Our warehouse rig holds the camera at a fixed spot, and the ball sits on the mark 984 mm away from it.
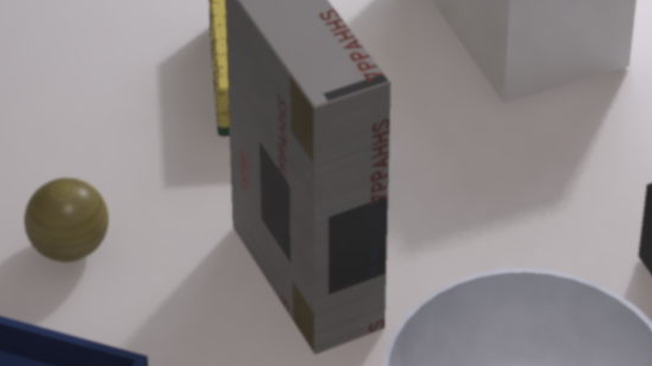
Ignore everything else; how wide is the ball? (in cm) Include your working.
Distance ≈ 98.4 cm (from the question)
Opposite edges: (24, 219), (108, 219)
Size in the image = 108 - 24 = 84 px
Focal length ≈ 2430 px
True size = distance · size in the image / focal length = 98.4 · 84 / 2430 = 3.4 cm
